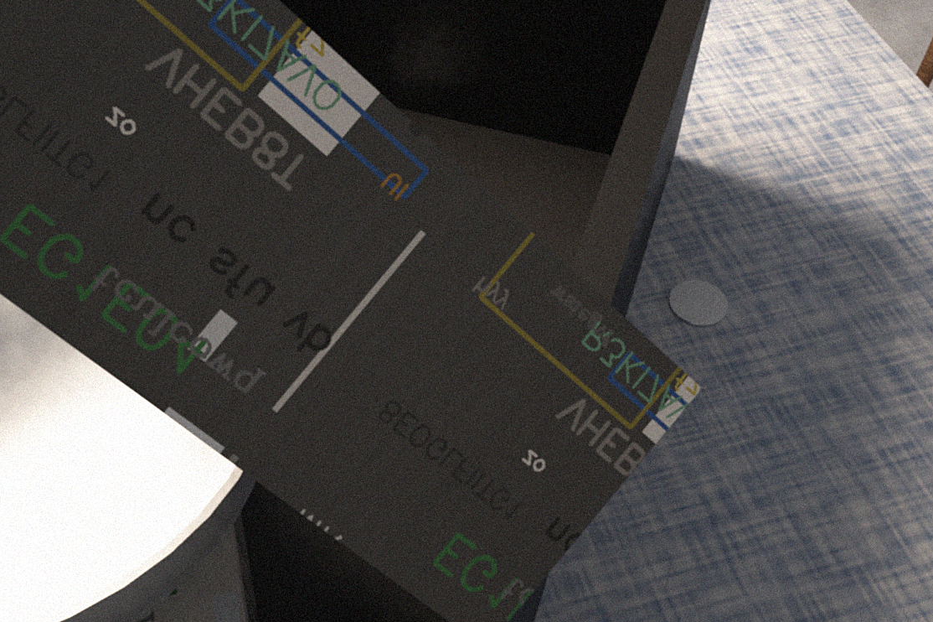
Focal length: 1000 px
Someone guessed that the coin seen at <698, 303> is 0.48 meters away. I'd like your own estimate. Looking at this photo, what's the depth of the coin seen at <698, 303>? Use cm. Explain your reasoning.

True size ≈ 2.5 cm
Opposite edges: (670, 294), (726, 312)
Apparent size = sqrt((726 - 670)^2 + (312 - 294)^2) = 59 px
Distance from the camera = focal length * true size / apparent size = 1000 * 2.5 / 59 = 42.4 cm
